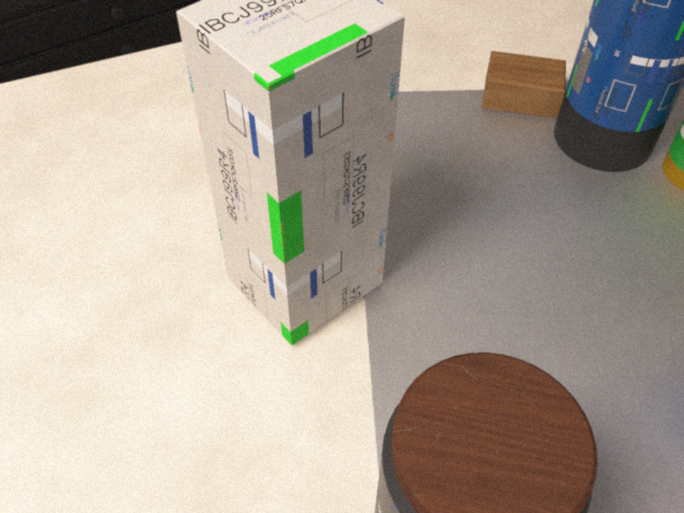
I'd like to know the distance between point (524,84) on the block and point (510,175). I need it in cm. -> The segment joining point (524,84) on the block and point (510,175) has a length of 7.9 centimetres.
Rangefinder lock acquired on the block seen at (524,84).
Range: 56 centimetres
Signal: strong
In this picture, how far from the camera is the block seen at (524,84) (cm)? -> The range from the camera to the block seen at (524,84) is 56 centimetres.
